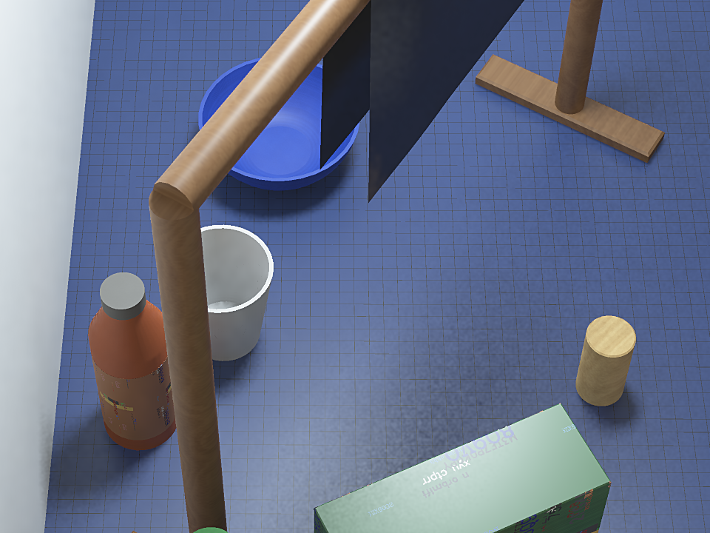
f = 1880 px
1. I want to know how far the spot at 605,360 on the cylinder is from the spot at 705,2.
1.4ft
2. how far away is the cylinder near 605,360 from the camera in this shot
4.4ft
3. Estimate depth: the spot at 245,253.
4.6ft
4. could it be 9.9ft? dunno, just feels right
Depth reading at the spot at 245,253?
4.6ft
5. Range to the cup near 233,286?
4.7ft
